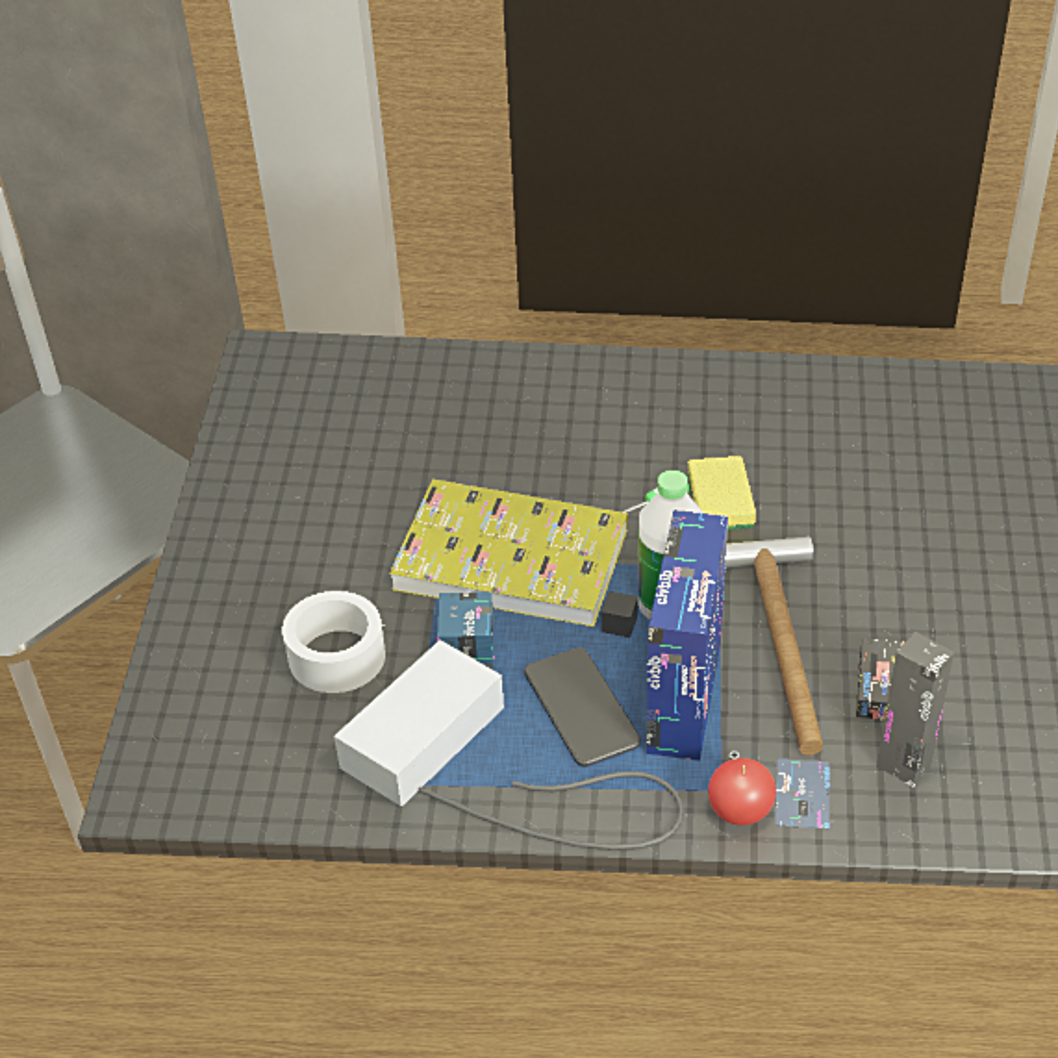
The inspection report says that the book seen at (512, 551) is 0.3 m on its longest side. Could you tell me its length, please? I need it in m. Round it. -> 0.3 m
